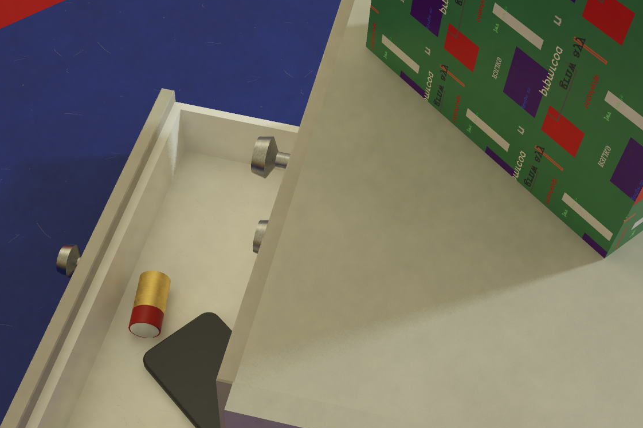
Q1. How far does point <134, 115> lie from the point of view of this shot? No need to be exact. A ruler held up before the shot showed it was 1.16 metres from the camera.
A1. 1.16 metres

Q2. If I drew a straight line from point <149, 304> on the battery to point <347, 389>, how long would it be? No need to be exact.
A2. Approx. 0.43 metres

